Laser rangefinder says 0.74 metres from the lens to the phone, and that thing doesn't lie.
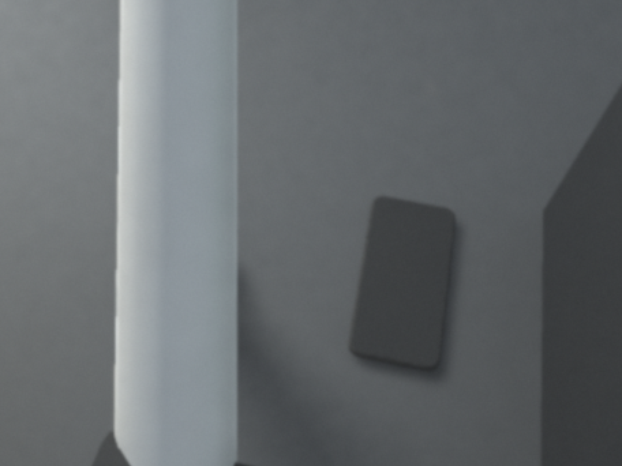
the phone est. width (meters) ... 0.07
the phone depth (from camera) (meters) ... 0.74
